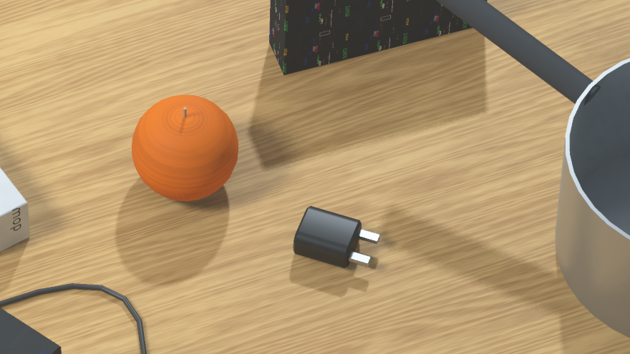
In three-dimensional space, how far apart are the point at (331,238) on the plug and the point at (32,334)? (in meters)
0.36 m
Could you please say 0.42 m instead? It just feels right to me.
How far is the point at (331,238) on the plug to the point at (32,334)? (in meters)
0.36 m
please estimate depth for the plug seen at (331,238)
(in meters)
2.3 m
